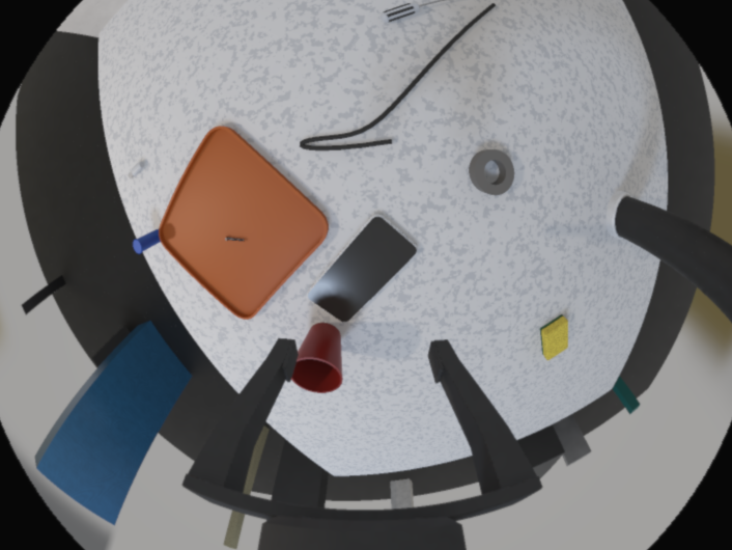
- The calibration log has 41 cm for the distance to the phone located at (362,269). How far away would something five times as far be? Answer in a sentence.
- That comes to 205 cm.
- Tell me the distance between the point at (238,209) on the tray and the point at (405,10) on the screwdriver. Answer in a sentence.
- I get 43 cm.
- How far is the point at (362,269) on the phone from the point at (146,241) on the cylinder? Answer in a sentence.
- I get 44 cm.
